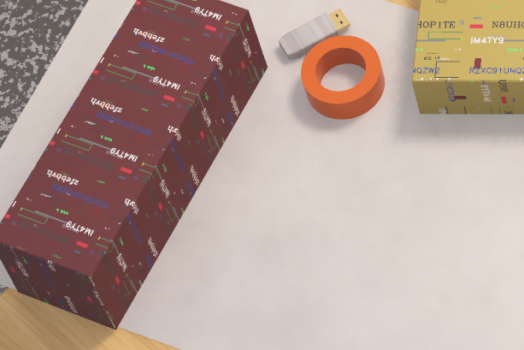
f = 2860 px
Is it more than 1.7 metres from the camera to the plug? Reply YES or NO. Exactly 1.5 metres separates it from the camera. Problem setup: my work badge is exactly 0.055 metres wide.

NO

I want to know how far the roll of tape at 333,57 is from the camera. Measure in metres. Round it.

1.5 metres

